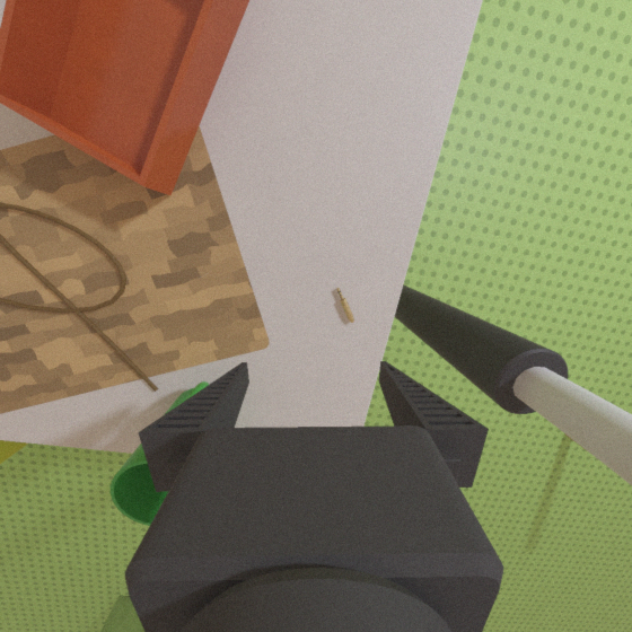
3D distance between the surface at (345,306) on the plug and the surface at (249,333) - 11.3 cm
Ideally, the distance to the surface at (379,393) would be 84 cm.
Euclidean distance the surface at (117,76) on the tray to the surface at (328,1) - 18.7 cm
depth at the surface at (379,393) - 132 cm
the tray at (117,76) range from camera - 21.1 cm
